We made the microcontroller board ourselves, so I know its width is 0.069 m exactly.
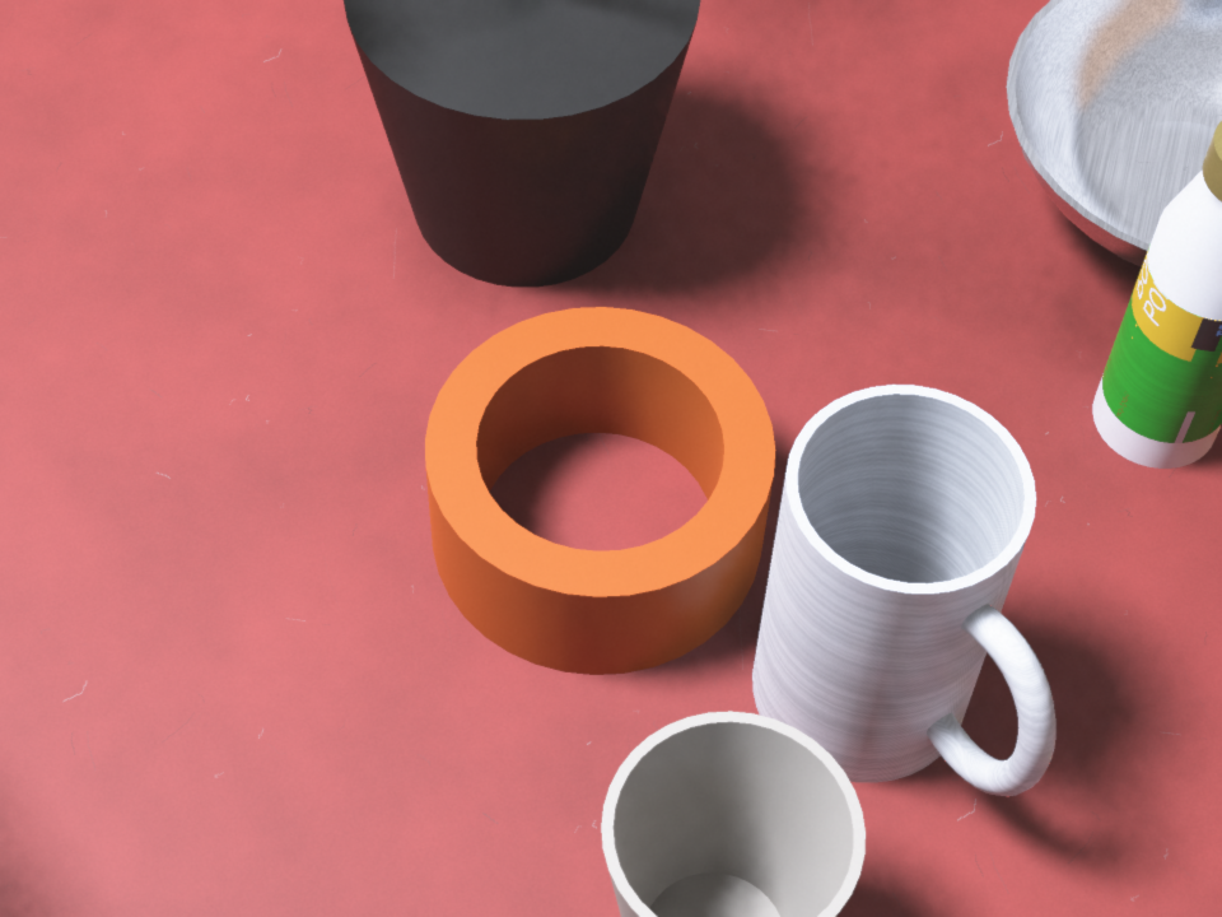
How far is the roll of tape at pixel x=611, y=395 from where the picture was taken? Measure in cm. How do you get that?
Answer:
Actual size ~ 10.3 cm
Endpoints: (428, 490), (770, 490)
Apparent size = 770 - 428 = 342 px
Focal length ~ 2120 px
Distance from the camera = focal length * actual size / apparent size = 2120 * 10.3 / 342 = 63.8 cm
